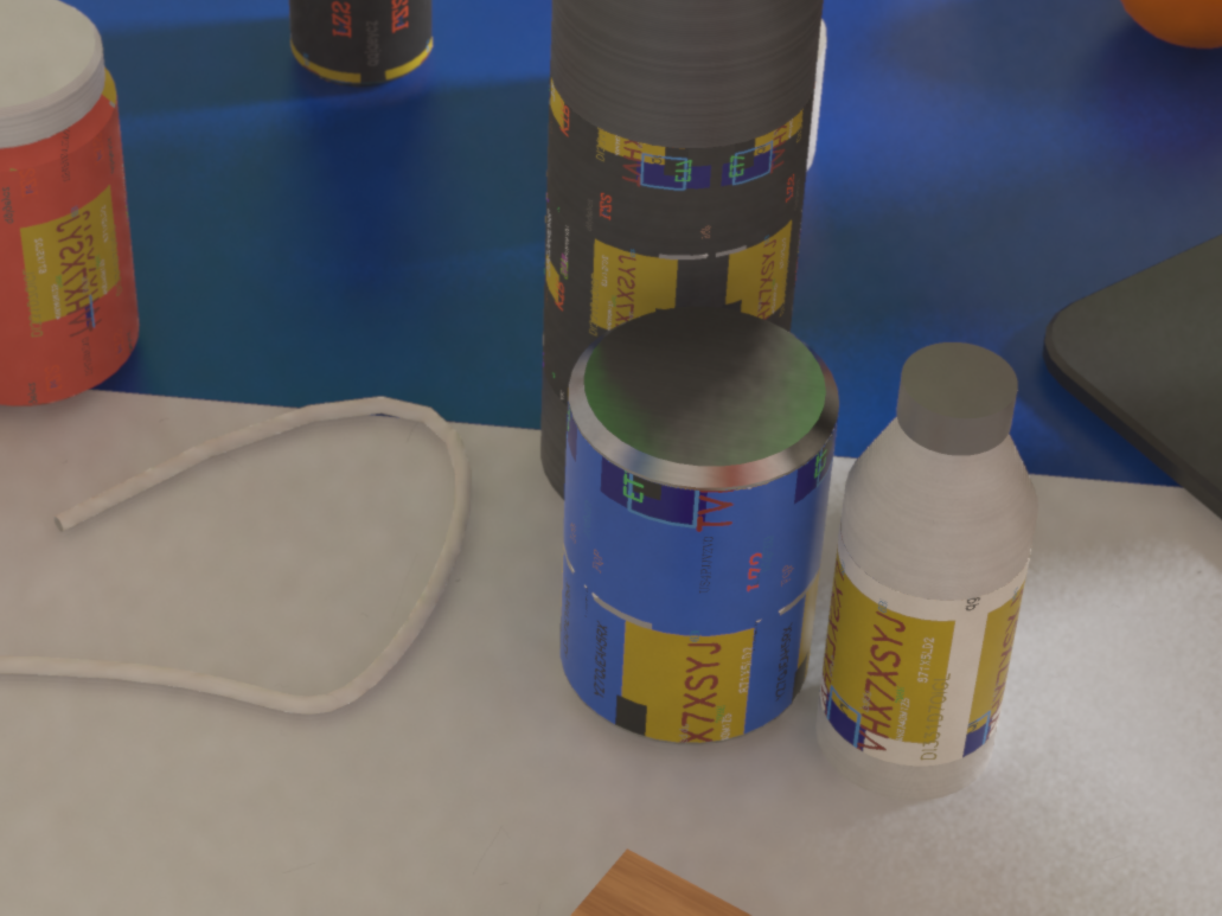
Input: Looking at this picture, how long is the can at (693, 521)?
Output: 5 inches.
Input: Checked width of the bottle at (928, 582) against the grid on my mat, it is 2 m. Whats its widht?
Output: Roughly 2 inches. The 2 m figure must have the wrong number or unit.
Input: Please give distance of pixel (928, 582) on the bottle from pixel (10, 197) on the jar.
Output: 12.1 inches.
